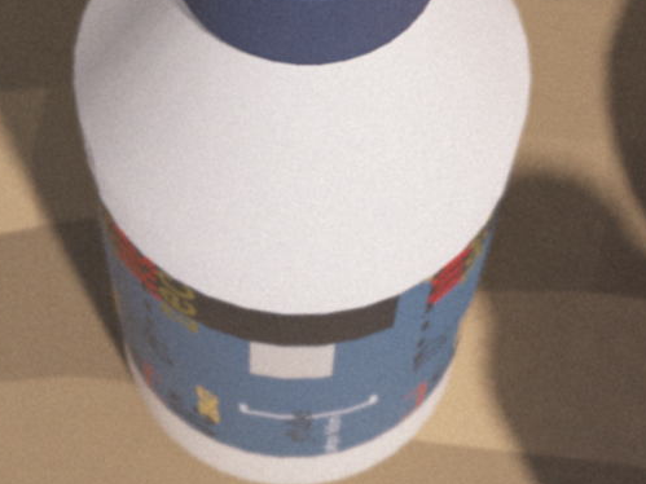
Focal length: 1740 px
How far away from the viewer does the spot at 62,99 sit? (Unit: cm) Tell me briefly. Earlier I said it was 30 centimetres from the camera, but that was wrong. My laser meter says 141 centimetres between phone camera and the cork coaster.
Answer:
I'd estimate 30.8 cm.
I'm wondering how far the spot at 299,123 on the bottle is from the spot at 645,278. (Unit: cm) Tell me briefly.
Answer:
Straight line: 12.5 cm.
